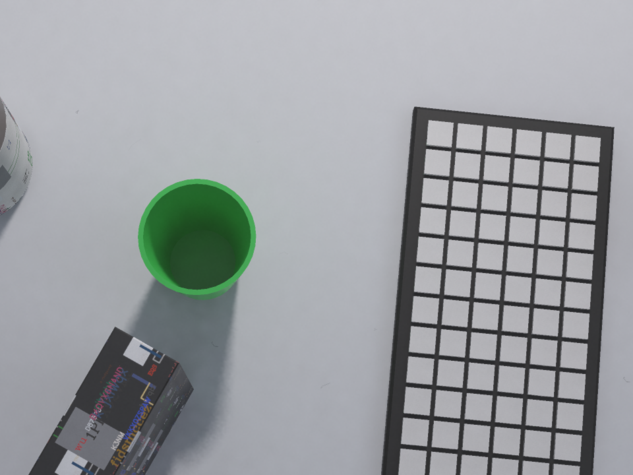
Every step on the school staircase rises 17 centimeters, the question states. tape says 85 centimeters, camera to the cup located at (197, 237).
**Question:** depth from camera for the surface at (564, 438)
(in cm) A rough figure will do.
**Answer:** 83 centimeters

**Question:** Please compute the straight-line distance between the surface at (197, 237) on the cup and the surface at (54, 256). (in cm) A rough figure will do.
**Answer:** 8 centimeters

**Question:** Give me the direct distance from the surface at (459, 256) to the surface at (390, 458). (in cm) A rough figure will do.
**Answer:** 12 centimeters

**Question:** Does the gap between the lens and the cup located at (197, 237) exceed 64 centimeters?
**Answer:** Yes

